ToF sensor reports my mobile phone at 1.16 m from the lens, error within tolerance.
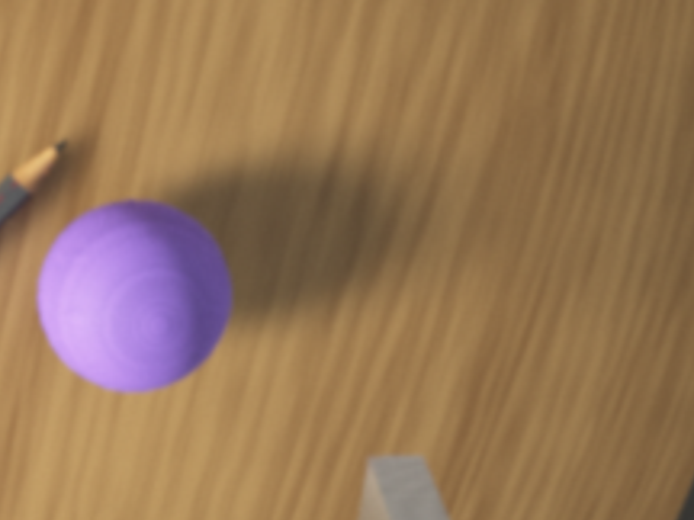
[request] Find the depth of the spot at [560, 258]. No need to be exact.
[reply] 0.27 m
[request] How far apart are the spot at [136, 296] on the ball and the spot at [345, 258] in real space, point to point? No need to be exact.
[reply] 0.08 m
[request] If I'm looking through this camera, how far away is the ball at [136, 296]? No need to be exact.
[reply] 0.17 m
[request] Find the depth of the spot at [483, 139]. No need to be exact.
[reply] 0.25 m
